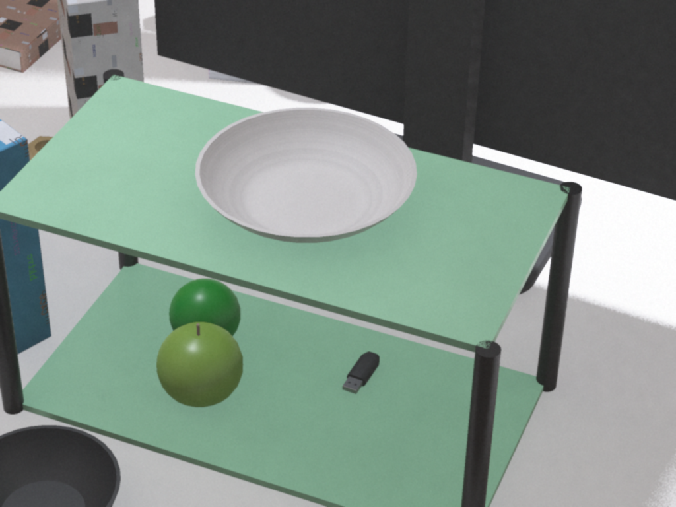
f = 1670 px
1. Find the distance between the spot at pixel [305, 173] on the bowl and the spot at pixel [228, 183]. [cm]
5.9 centimeters
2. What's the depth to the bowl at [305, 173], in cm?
119.6 centimeters
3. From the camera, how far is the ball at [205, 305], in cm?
129.5 centimeters
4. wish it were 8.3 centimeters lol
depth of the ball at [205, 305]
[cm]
129.5 centimeters
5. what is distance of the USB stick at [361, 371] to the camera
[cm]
129.9 centimeters
